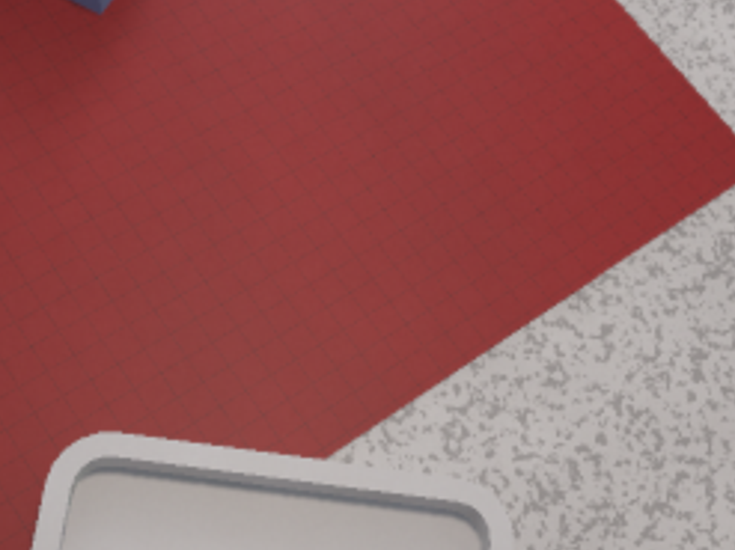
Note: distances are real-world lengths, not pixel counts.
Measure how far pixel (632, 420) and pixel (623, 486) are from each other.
0.9 inches
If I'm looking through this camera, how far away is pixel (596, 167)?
16 inches
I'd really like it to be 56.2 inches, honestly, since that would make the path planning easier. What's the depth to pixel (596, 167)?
16 inches
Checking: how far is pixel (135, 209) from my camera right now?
14.5 inches
